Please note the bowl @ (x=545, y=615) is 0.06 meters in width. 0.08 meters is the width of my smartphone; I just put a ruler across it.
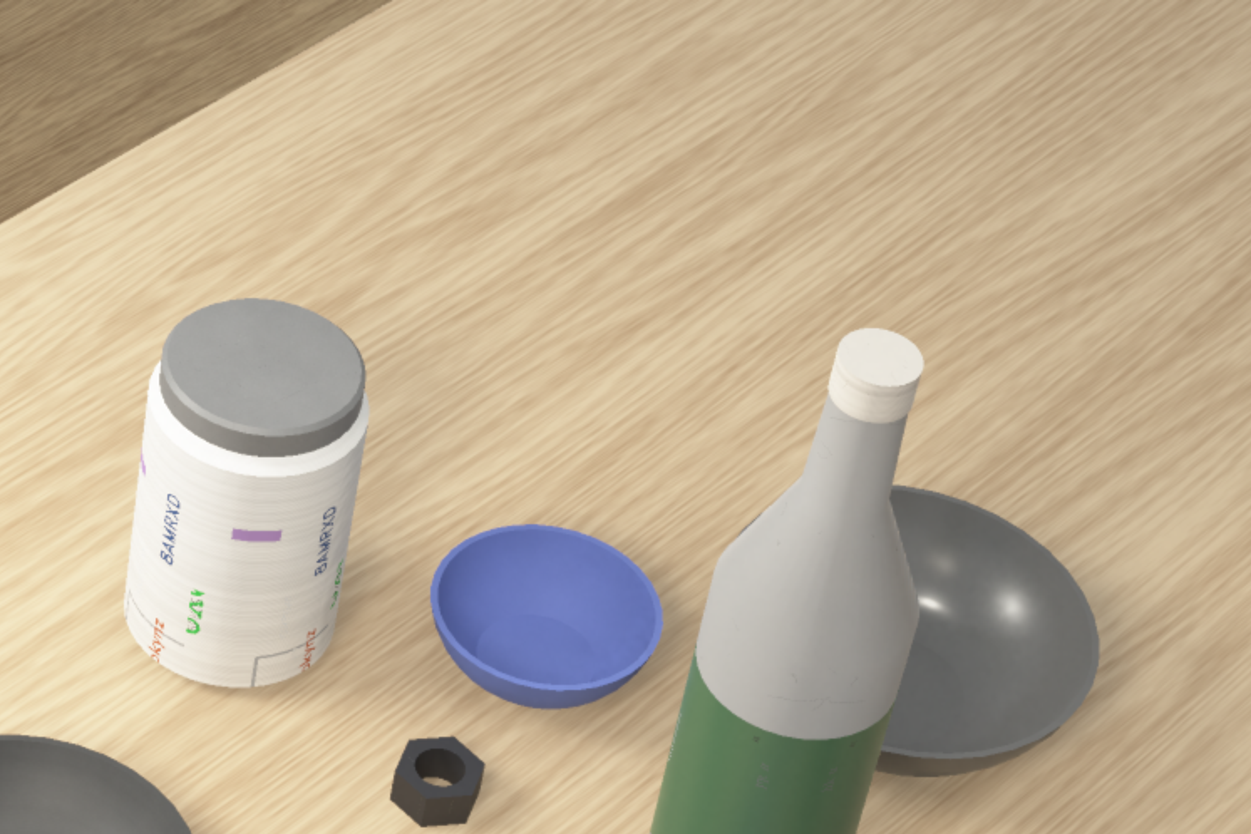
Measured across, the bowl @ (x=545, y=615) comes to 0.06 meters.
